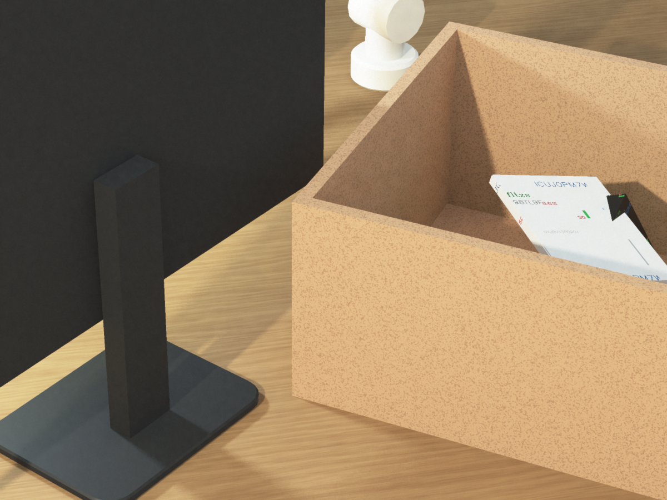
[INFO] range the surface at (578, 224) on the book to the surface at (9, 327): 57 cm
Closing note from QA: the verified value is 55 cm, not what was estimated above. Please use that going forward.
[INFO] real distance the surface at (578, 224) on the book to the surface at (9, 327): 55 cm
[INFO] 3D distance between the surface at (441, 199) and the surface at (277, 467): 45 cm
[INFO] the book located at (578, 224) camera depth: 174 cm
